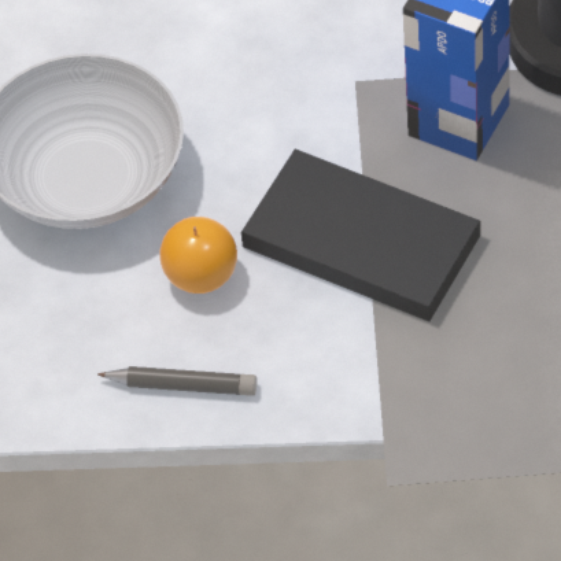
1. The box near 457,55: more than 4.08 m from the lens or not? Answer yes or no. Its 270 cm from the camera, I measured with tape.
No.
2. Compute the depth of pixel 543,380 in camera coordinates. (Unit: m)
2.68 m.
